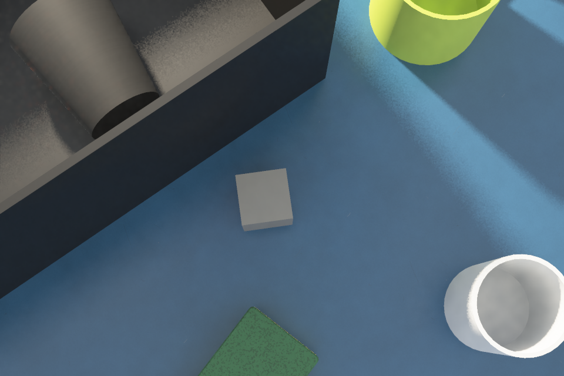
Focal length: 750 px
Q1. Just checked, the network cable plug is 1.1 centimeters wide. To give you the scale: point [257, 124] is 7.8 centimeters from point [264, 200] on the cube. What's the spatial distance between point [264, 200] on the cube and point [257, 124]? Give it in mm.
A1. 78 millimeters

